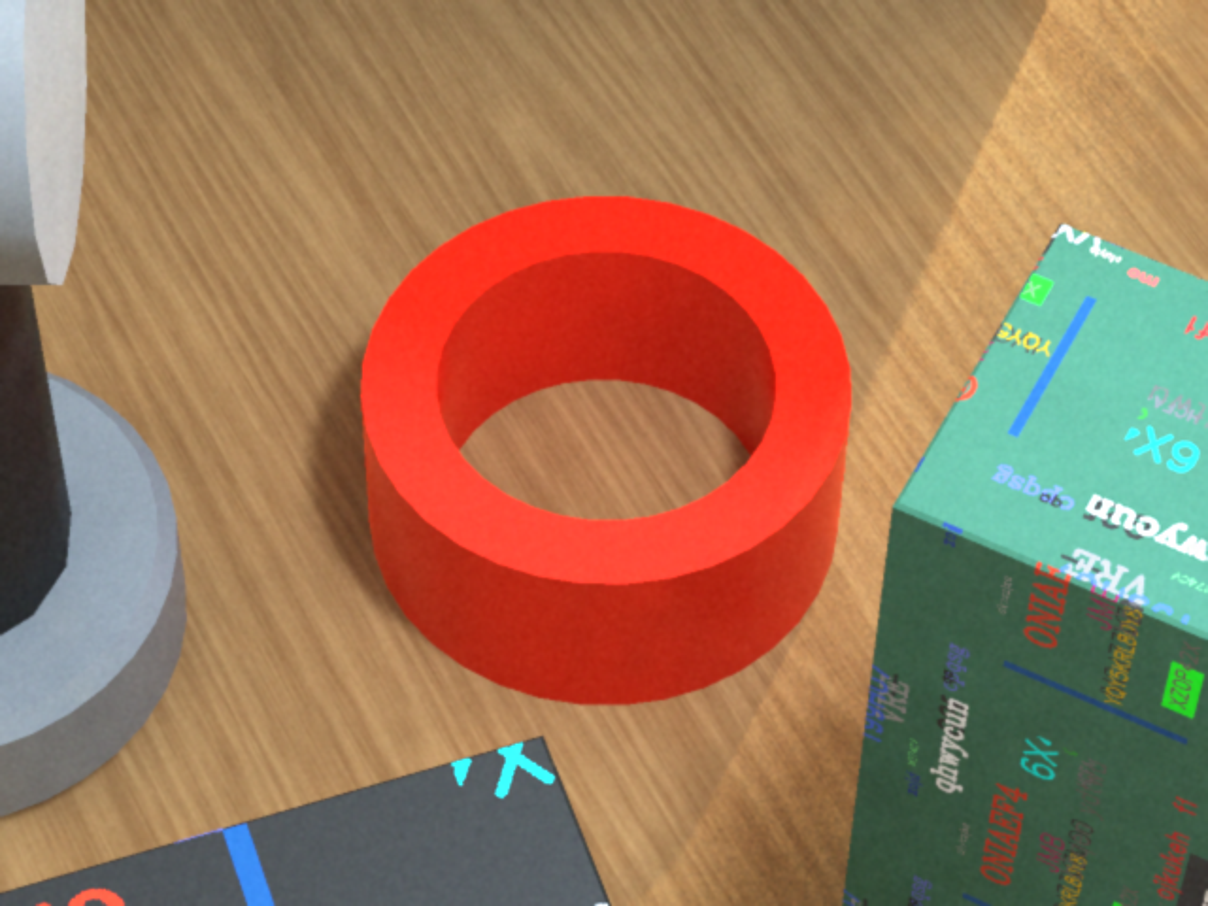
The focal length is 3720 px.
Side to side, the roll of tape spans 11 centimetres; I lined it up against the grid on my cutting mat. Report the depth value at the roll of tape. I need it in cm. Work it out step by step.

Actual size ≈ 11.0 cm (given)
Opposite edges: (365, 451), (846, 451)
Size in the image = 846 − 365 = 481 px
Depth = focal length × actual size / size in the image = 3720 × 11.0 / 481 = 85.1 cm
